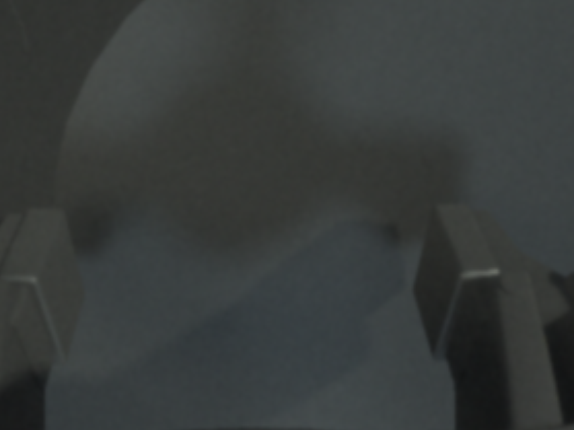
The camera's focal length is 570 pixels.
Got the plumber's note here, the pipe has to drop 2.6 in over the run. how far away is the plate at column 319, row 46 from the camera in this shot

3.7 in

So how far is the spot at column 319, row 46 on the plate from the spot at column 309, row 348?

2.6 in

